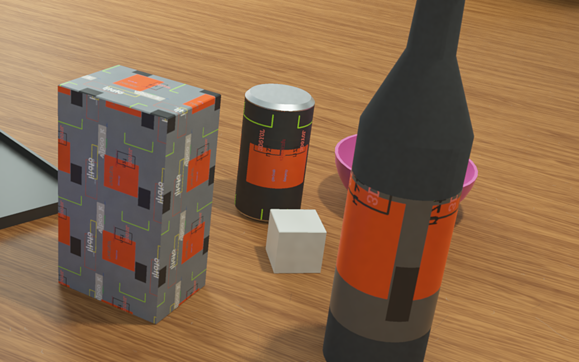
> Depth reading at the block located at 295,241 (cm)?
70 cm.
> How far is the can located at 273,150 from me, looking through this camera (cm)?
76 cm.
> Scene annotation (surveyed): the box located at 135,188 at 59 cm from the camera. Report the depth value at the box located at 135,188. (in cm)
59 cm.
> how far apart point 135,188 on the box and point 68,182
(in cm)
6 cm.
